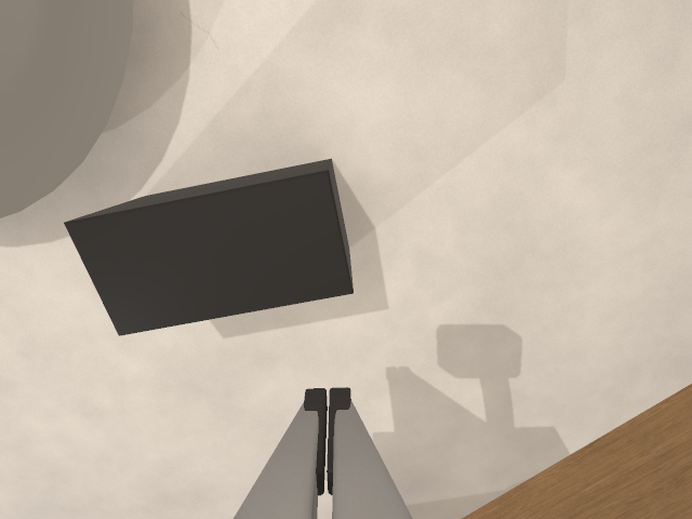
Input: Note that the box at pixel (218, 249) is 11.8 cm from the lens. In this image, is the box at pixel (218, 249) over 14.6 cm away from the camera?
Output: No.
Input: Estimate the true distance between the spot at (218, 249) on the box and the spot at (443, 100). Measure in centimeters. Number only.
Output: 11.4
